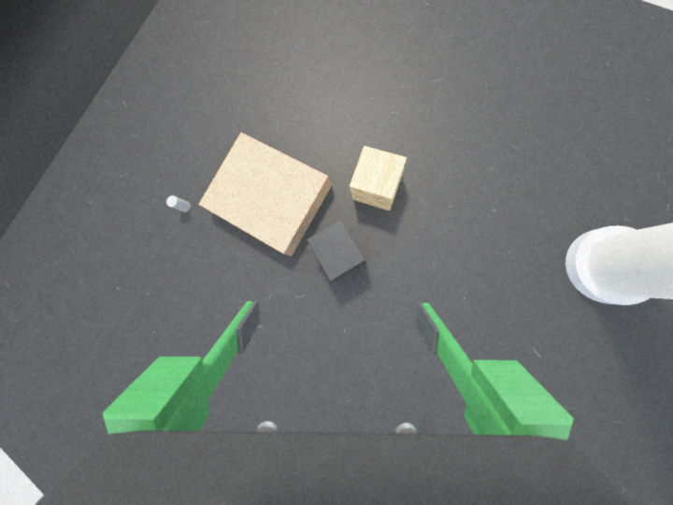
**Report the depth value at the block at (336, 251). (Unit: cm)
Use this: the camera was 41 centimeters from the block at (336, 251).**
That's 41 centimeters.

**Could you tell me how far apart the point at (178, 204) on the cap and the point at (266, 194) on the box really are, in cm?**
It comes to 17.9 centimeters.

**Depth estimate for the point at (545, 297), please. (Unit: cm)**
42 centimeters from the camera.

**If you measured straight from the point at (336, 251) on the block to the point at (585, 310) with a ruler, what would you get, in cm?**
Straight line: 39.3 centimeters.

